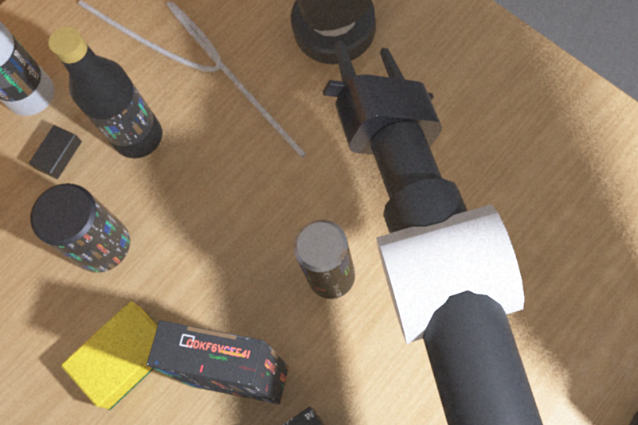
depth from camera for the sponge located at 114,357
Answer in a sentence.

That's 906 millimeters.

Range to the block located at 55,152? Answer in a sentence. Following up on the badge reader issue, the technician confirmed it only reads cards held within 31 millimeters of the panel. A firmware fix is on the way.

Its depth is about 1004 millimeters.

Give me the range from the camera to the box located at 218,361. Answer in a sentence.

The depth is 773 millimeters.

